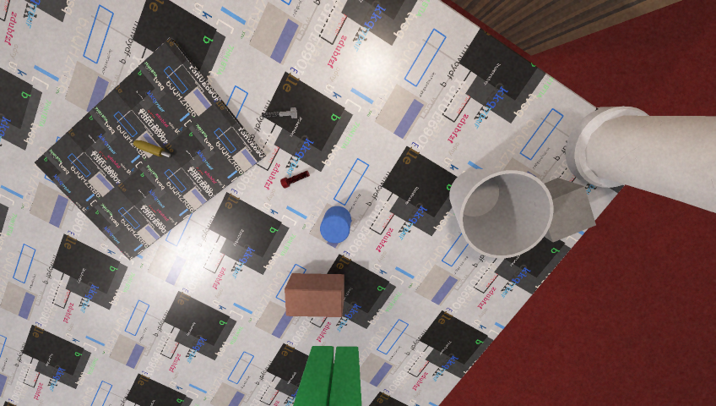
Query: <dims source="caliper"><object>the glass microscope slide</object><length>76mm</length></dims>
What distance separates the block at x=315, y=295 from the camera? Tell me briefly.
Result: About 381mm from the camera.
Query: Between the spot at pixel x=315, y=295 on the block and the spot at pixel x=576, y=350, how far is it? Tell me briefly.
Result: Just about 1233mm.
